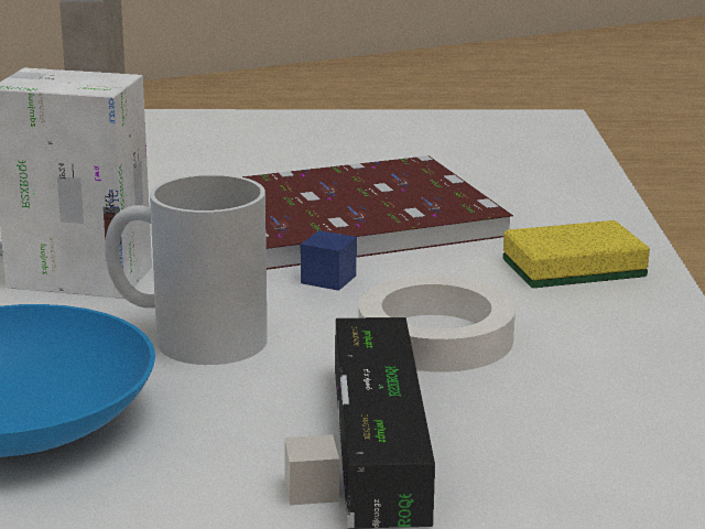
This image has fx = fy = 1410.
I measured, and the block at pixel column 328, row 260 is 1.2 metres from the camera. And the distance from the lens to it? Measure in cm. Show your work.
Depth = 120.0 cm, as given
So the depth is 120.0 cm.
